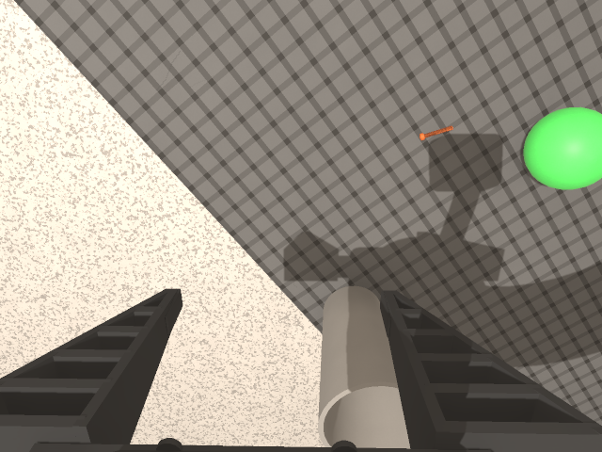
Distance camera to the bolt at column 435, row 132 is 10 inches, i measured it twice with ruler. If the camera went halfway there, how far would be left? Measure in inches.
5 inches.

